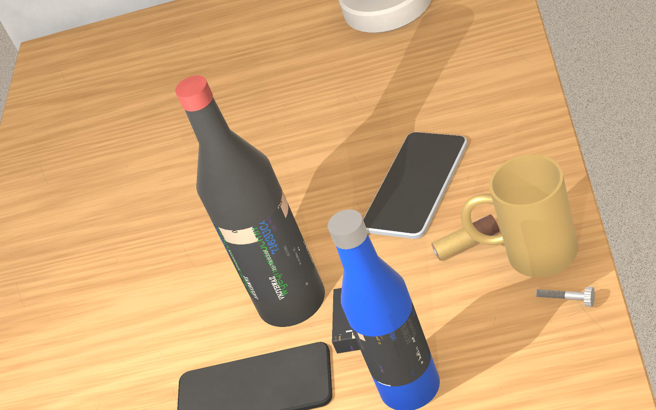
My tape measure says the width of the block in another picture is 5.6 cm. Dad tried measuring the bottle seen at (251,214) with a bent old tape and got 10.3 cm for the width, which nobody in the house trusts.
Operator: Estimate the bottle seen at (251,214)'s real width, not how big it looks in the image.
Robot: 7.4 cm
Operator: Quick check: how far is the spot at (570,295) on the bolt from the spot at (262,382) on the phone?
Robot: 31.7 cm
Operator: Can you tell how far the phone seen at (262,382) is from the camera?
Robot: 119 cm
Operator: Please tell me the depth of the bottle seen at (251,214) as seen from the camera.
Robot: 113.2 cm
